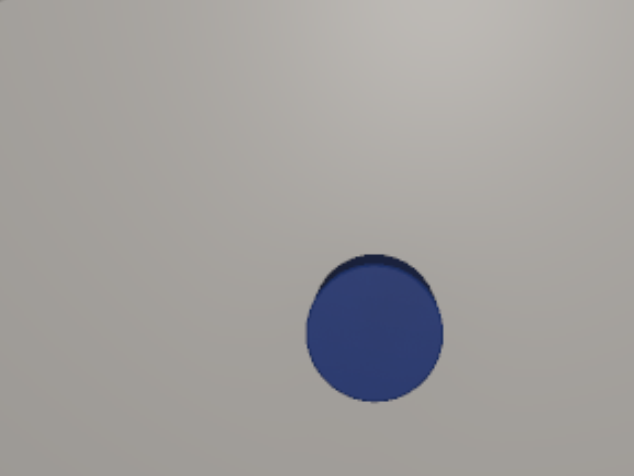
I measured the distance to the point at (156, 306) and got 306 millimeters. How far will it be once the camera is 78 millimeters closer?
It works out to 228 millimeters.

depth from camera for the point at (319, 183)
The camera is 298 millimeters from the point at (319, 183).

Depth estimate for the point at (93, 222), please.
It's 305 millimeters away.

